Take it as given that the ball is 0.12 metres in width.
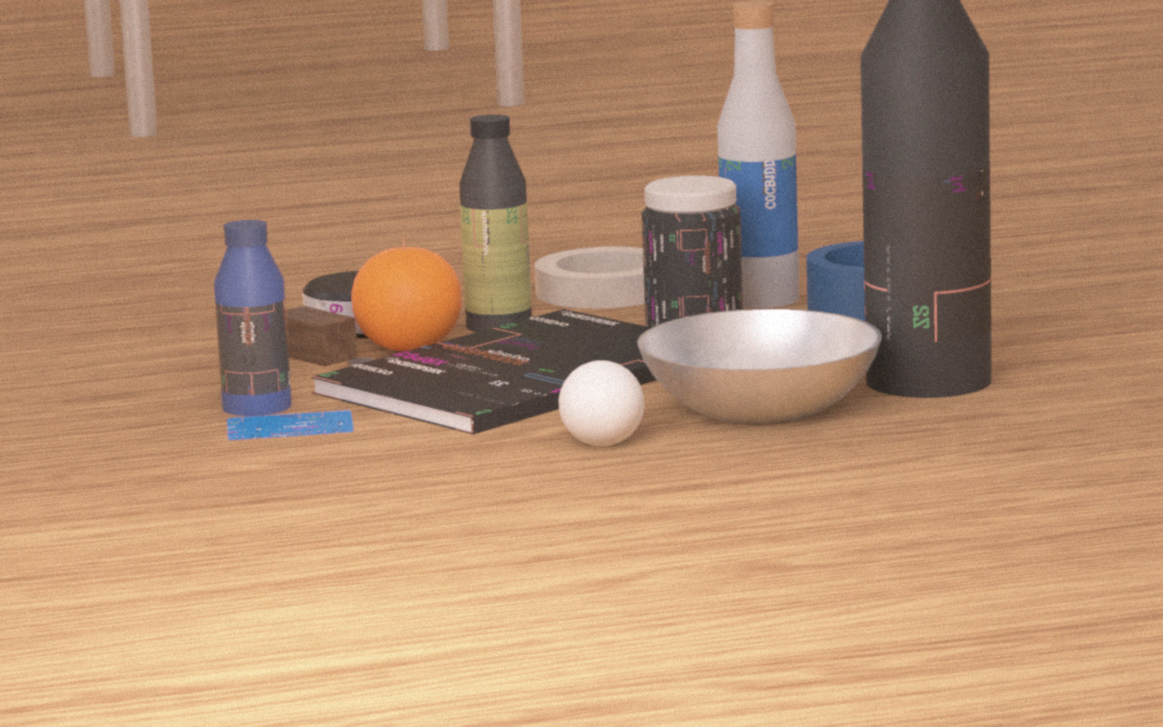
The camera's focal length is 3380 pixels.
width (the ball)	0.12 metres
